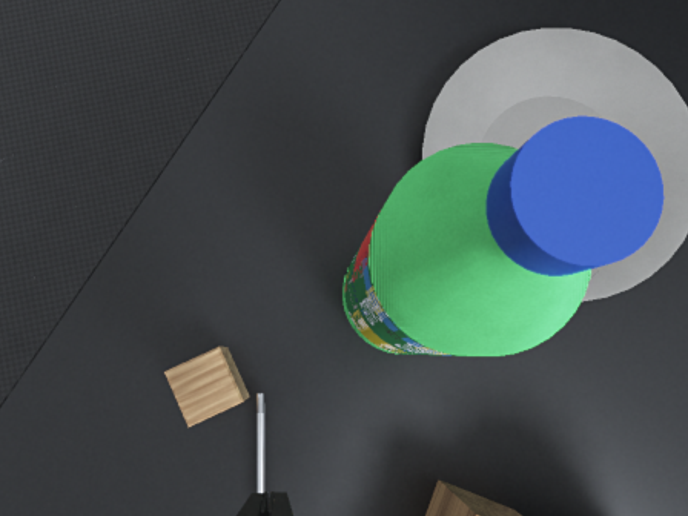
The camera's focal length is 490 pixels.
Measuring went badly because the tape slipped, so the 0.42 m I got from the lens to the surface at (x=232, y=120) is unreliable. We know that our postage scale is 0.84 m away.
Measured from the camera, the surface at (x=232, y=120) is 0.28 m away.
